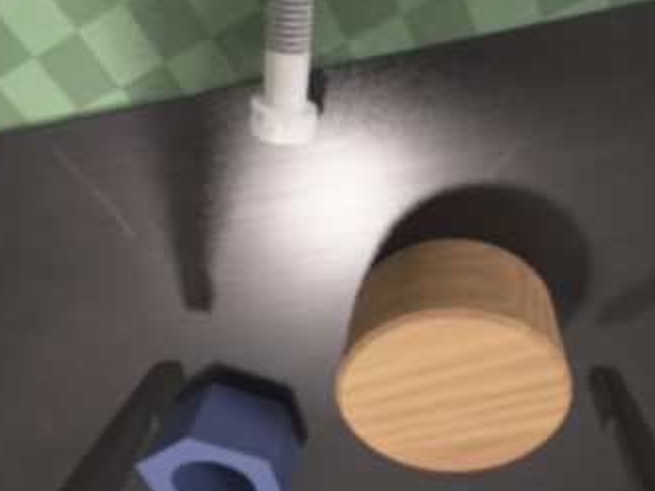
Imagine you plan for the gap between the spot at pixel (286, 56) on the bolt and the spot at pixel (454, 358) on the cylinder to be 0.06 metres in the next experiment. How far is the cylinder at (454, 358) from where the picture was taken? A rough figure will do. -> Approx. 0.11 metres
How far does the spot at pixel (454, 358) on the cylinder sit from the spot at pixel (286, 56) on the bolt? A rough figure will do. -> Approx. 0.07 metres
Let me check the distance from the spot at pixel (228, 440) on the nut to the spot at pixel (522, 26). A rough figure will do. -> Approx. 0.13 metres
